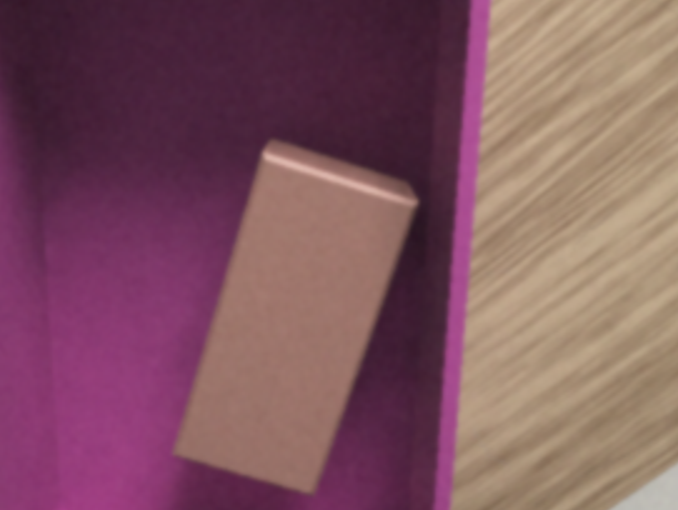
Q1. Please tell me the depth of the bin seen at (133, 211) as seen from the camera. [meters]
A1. 0.234

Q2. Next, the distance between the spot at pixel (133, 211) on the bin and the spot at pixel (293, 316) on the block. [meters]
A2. 0.06

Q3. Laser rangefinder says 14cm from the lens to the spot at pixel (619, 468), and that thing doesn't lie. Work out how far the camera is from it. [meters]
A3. 0.14

